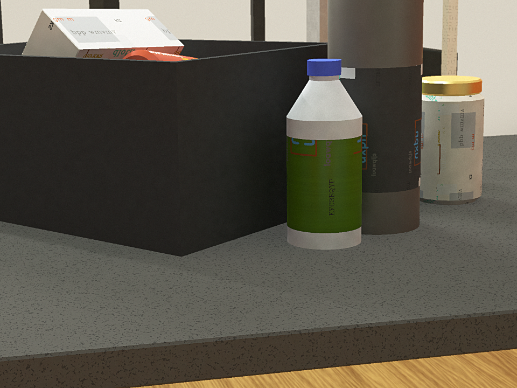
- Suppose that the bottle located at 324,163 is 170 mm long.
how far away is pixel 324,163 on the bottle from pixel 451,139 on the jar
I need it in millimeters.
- About 227 mm
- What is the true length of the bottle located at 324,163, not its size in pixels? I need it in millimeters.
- 170 mm
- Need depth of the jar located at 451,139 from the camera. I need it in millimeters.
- About 1102 mm
